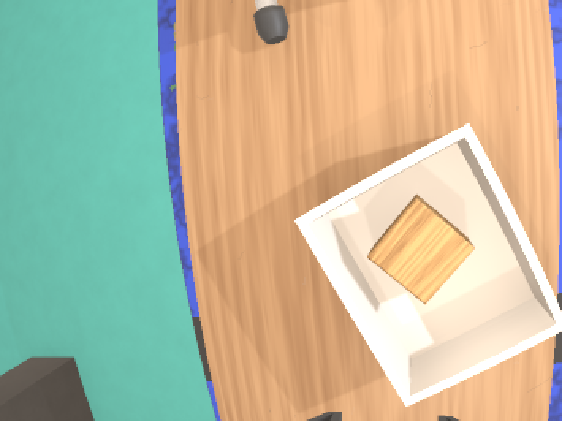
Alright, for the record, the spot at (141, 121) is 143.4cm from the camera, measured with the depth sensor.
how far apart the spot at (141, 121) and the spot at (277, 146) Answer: Roughly 114.9cm.
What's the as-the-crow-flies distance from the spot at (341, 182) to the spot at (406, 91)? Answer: Roughly 9.4cm.
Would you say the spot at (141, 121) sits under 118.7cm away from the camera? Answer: No.
